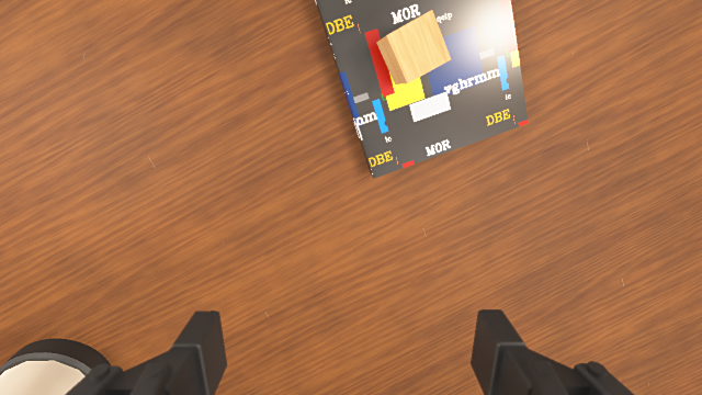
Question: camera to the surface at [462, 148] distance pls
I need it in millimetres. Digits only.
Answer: 295

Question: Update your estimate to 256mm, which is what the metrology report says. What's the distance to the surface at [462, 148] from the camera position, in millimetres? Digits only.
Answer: 256

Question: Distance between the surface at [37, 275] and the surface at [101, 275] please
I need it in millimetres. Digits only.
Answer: 43

